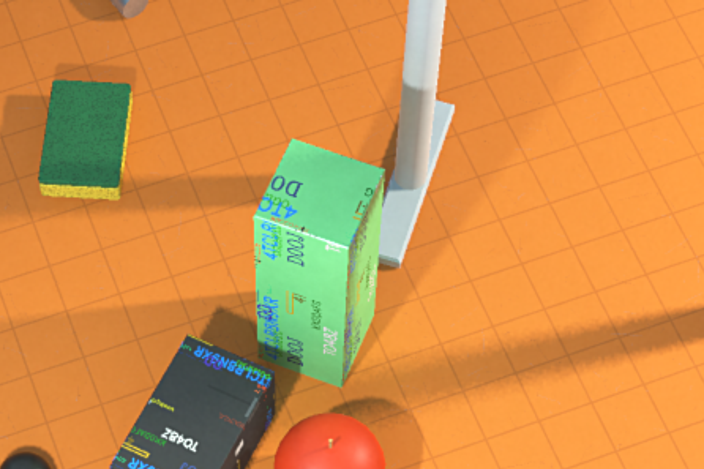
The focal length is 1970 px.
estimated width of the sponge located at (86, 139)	0.07 metres
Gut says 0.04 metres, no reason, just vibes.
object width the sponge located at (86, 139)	0.07 metres
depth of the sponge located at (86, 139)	1.61 metres
